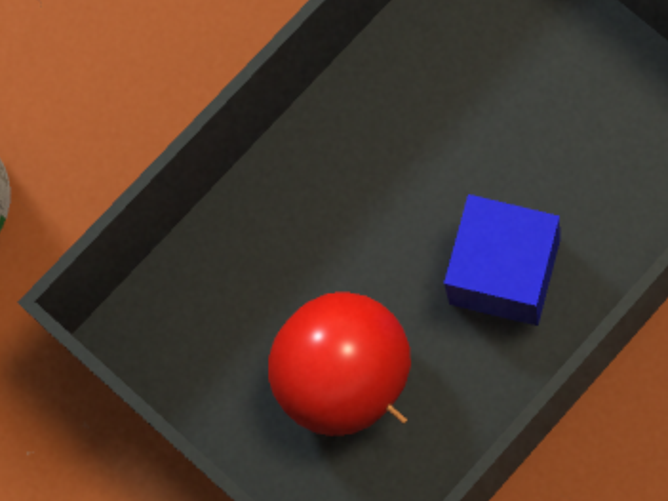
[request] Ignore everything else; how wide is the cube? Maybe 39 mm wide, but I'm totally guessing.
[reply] 44 mm
